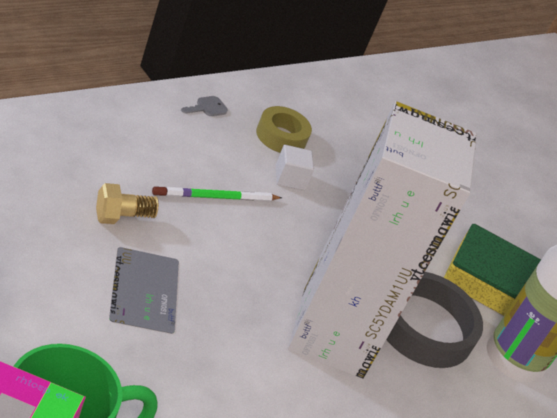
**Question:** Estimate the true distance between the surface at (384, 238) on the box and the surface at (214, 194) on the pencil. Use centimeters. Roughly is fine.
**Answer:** 24 centimetres.

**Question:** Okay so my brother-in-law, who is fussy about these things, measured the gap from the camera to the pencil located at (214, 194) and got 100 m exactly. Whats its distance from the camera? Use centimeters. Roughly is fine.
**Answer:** About 104 centimetres, going by the photo. Is 100 m a typo?

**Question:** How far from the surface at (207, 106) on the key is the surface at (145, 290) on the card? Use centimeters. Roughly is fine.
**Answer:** 28 centimetres.

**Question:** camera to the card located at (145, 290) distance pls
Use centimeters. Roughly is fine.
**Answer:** 94 centimetres.

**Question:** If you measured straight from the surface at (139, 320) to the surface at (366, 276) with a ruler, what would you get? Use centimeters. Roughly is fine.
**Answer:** 19 centimetres.

